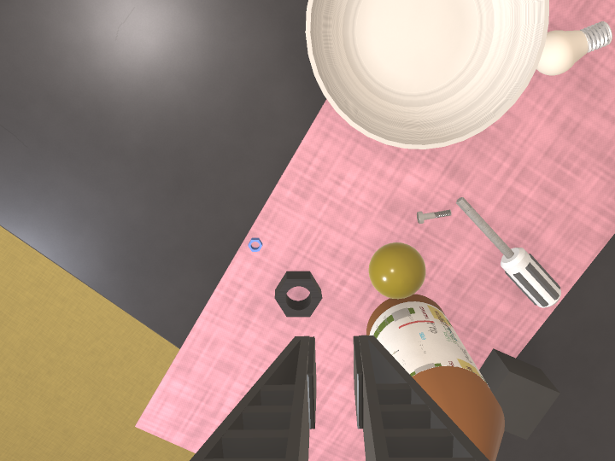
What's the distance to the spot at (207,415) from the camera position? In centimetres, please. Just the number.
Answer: 46.7
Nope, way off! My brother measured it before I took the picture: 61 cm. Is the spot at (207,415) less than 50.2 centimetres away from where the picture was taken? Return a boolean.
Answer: false
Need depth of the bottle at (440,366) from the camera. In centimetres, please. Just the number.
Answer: 43.8
